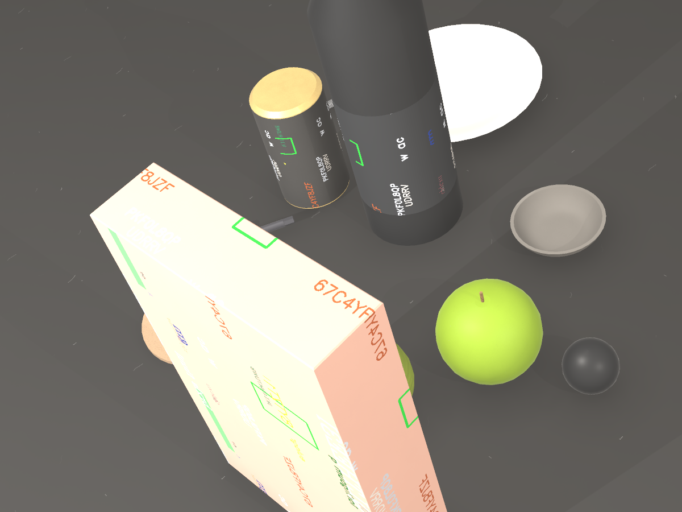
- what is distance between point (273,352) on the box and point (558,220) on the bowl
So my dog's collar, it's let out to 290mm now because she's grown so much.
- Point (273,352) on the box and point (558,220) on the bowl are 449mm apart.
